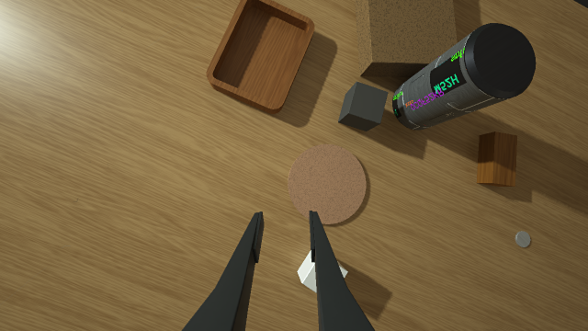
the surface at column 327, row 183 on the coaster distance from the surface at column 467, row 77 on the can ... 16.7 centimeters.
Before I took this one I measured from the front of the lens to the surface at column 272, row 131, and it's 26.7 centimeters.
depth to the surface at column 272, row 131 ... 26.7 centimeters.
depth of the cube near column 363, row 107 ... 24.5 centimeters.
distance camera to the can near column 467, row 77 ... 18.3 centimeters.
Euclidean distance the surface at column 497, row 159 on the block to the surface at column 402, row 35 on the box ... 17.6 centimeters.
